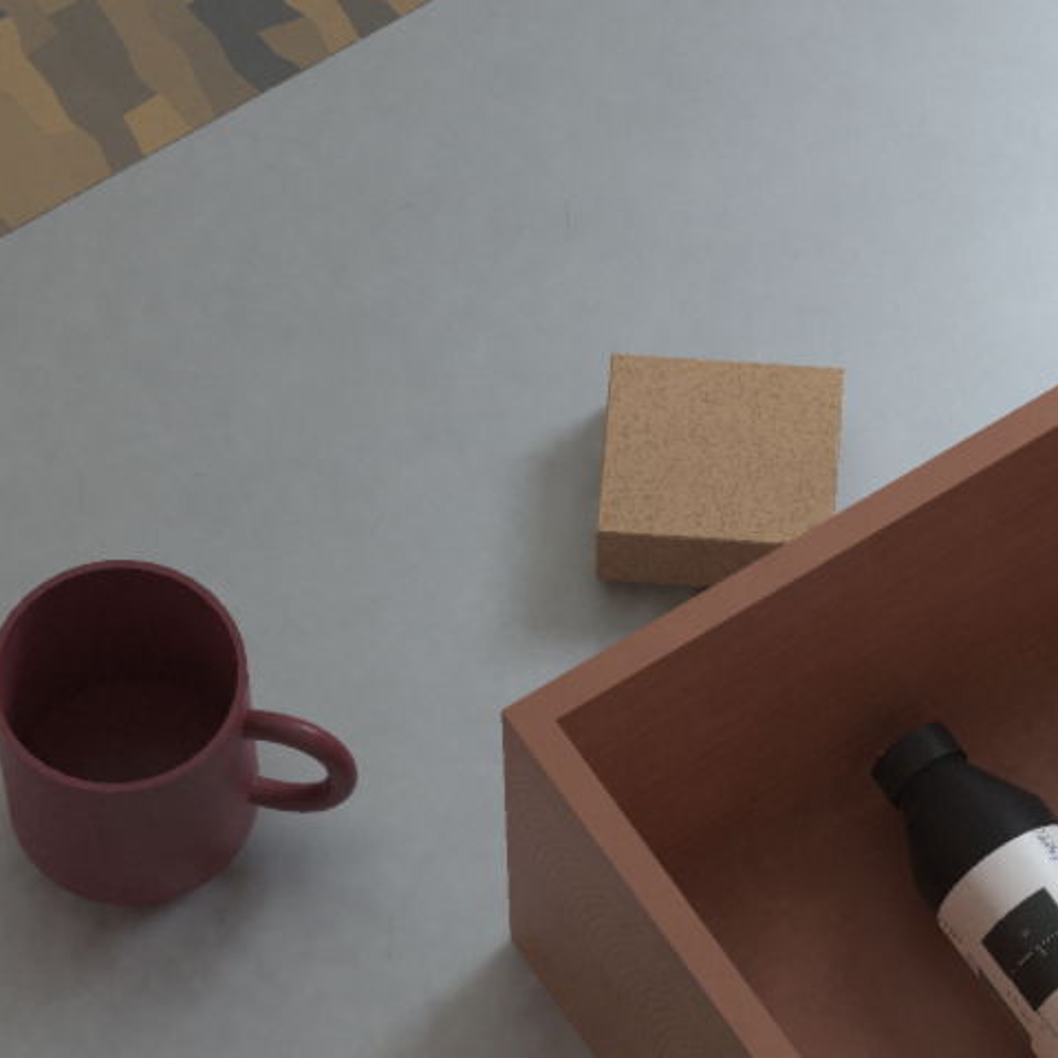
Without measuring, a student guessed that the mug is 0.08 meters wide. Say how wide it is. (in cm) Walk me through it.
Depth: about 233.0 cm
Endpoints: (7, 801), (245, 661)
Span in the image = sqrt((245 - 7)^2 + (801 - 661)^2) = 276 px
Focal length: about 7110 px
Real span = depth * span in the image / focal length = 233.0 * 276 / 7110 = 9.0 cm
